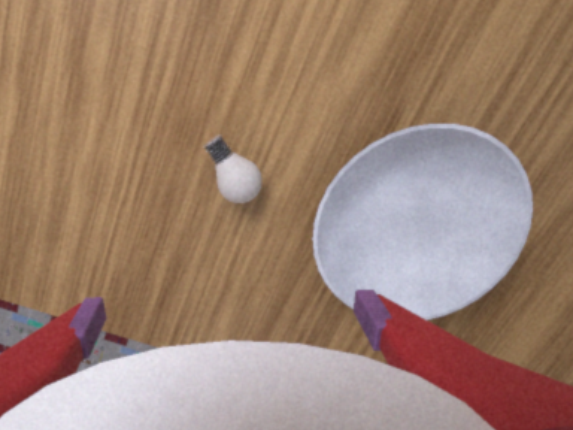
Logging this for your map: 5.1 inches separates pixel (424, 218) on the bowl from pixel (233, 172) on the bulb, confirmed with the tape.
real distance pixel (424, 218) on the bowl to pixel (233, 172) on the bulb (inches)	5.1
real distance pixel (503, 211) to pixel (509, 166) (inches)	1.2
